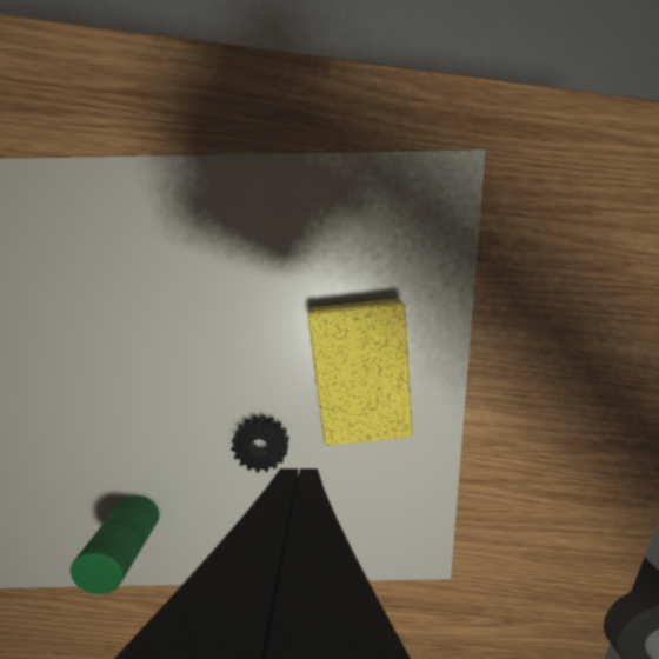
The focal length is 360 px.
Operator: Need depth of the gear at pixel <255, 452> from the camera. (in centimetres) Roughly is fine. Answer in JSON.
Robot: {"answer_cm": 31}
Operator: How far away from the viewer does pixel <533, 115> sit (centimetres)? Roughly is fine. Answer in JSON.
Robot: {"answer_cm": 26}
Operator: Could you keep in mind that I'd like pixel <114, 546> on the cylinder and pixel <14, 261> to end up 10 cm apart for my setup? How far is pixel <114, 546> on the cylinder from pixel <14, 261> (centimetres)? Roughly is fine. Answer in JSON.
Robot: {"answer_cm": 24}
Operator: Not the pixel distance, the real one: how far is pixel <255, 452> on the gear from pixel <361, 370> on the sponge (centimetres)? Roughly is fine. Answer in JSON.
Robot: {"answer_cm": 12}
